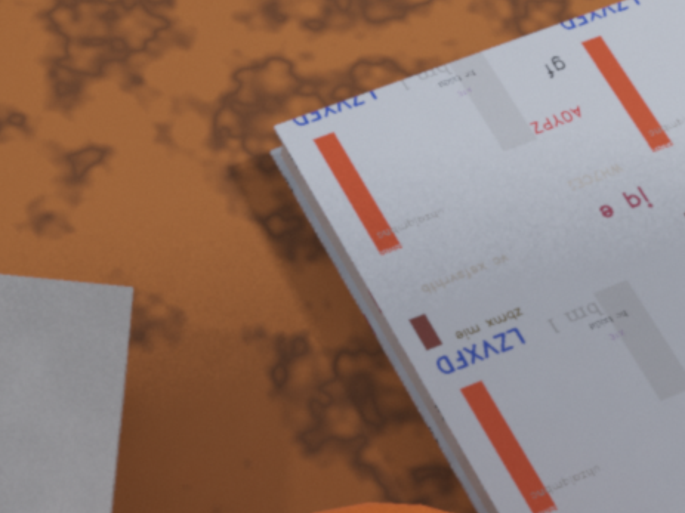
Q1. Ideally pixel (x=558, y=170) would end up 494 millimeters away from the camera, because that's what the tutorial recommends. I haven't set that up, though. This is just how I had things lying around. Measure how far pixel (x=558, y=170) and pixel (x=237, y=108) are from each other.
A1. 74 millimeters

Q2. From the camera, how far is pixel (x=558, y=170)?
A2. 588 millimeters

